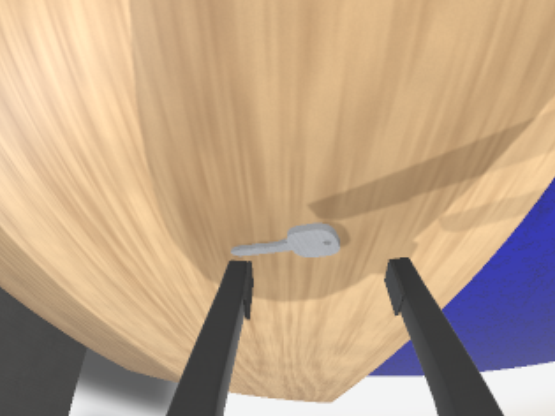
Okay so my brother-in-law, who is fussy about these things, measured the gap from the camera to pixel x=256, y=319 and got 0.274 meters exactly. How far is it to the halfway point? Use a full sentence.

That comes to 0.137 meters.

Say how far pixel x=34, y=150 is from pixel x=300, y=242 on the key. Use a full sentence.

A straight line from pixel x=300, y=242 on the key to pixel x=34, y=150 would be 0.14 meters long.

